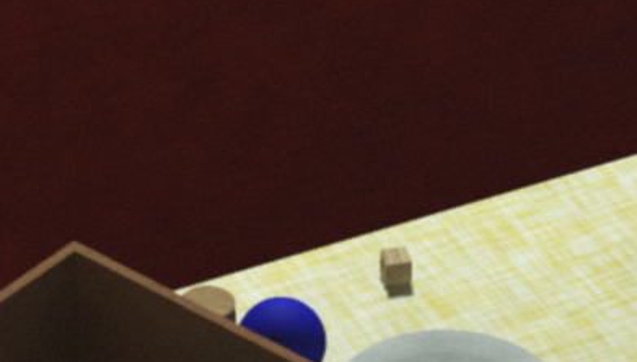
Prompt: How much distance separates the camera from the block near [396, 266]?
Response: 2.26 m.

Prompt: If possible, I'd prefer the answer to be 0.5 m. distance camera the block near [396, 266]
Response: 2.26 m.

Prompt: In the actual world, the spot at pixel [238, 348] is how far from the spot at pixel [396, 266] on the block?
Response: 0.26 m.

